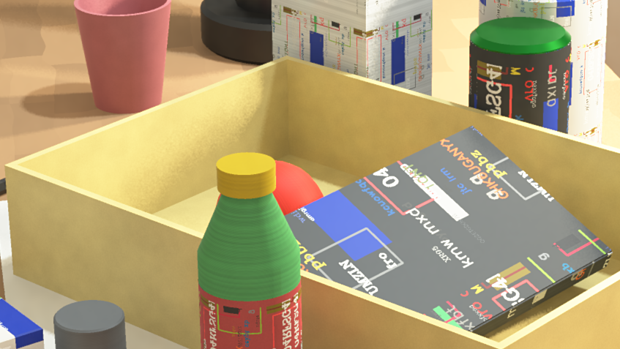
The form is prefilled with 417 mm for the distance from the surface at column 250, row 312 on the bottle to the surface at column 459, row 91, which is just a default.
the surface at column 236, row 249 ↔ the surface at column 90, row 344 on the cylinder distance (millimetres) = 146
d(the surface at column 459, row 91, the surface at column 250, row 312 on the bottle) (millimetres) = 579
